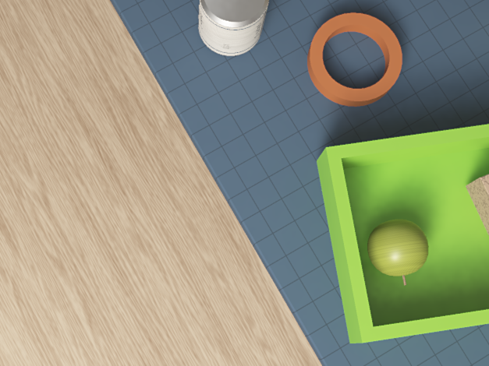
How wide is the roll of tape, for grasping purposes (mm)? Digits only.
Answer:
102
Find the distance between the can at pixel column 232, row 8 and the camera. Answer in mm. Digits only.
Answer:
1012
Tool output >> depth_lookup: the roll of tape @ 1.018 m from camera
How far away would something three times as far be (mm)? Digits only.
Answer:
3054
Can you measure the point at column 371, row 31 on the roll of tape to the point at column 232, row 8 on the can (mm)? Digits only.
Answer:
173
